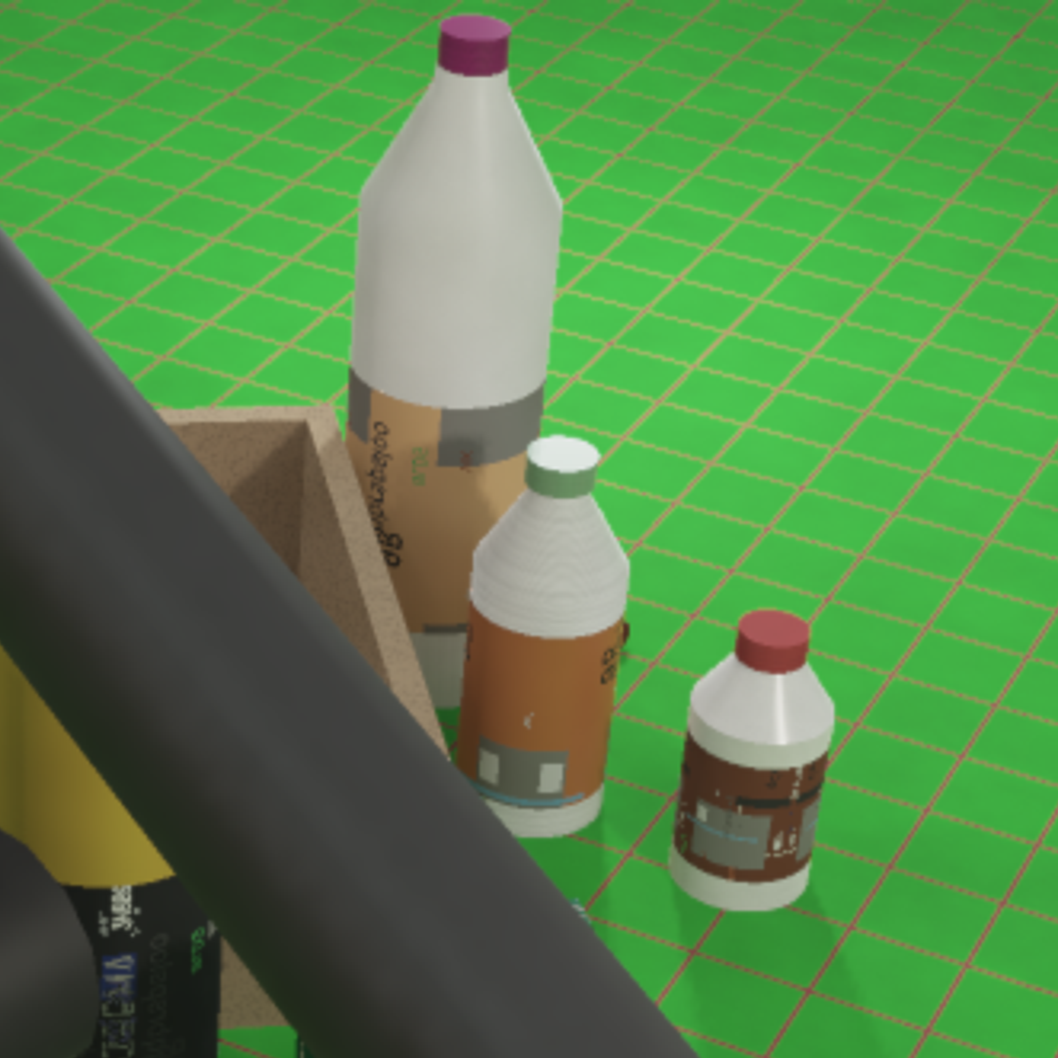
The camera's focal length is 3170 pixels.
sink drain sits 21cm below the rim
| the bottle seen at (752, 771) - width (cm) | 6 |
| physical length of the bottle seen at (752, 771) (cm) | 13 |
